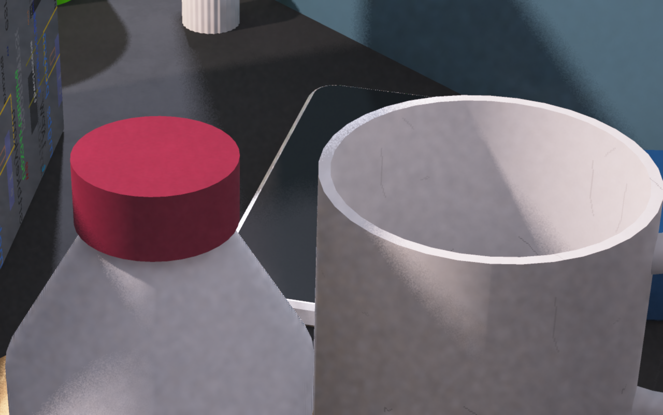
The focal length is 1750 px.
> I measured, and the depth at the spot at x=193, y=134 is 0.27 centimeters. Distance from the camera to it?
That 0.27 centimeters doesn't fit this picture. I'd estimate 31.9 centimeters.
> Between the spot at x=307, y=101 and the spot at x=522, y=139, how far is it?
16.9 centimeters
